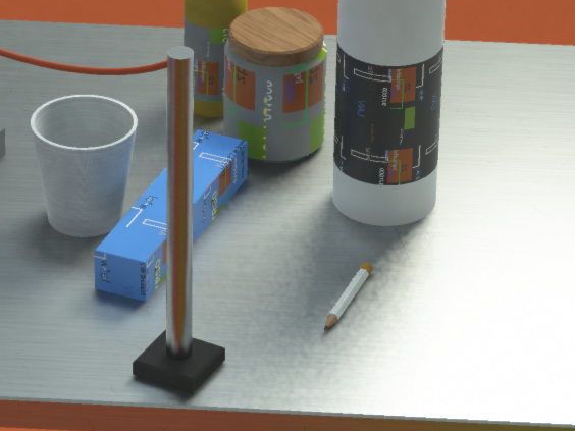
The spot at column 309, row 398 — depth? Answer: about 2.92 m
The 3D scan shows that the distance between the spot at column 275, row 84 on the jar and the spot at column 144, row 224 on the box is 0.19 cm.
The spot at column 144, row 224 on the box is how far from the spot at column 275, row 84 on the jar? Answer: It looks closer to 0.19 m, so I'd double-check that 0.19 cm.
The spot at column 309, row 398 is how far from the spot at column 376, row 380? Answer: about 0.06 m
